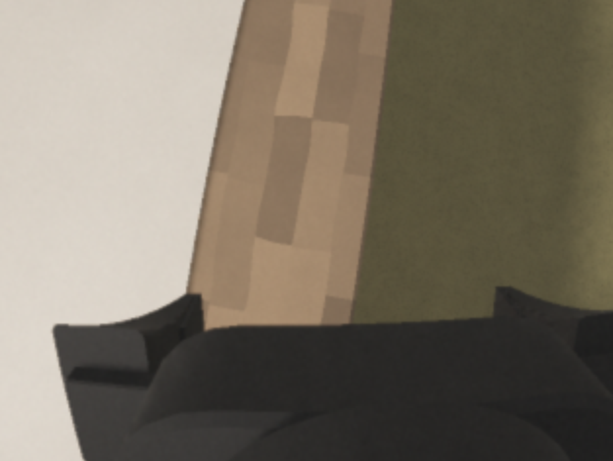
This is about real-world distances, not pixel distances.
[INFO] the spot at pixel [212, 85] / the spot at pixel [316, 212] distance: 0.076 m
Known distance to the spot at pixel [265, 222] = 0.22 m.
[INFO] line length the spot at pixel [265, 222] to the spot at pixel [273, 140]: 0.034 m
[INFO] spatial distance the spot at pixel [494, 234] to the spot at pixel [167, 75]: 0.825 m
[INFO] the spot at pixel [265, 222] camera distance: 0.22 m
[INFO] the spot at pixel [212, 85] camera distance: 0.219 m
